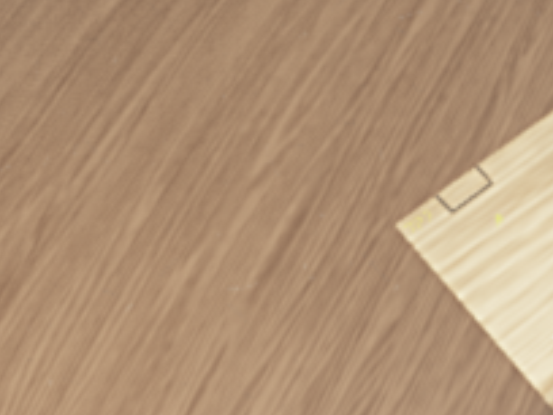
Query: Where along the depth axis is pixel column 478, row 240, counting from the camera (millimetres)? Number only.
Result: 394
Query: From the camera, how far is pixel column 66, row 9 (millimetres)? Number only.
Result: 553
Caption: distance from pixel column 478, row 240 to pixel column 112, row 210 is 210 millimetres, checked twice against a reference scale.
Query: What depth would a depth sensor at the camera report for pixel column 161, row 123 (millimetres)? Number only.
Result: 480
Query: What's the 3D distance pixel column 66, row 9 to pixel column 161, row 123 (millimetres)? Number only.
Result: 145
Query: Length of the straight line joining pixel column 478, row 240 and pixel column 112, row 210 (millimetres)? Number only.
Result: 210
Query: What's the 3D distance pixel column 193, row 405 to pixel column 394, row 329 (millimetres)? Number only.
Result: 108
